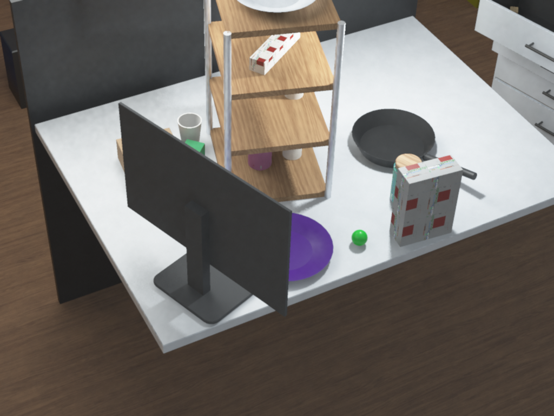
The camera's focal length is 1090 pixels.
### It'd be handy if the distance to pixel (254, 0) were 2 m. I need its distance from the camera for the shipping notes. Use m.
2.67 m

